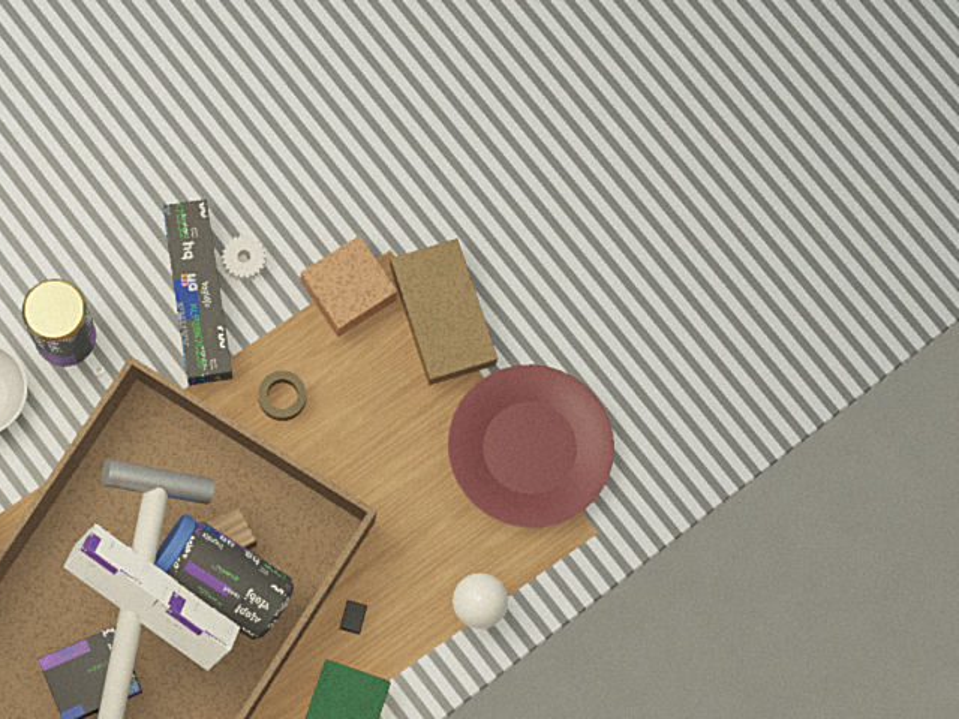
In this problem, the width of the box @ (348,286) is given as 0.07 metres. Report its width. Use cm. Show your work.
Physical span ≈ 7.0 cm (as stated)
Answer: 7.0 cm
